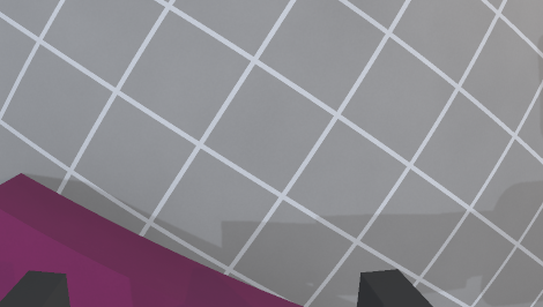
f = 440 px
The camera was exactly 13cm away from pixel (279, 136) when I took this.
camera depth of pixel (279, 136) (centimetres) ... 13
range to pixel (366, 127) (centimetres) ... 13.2
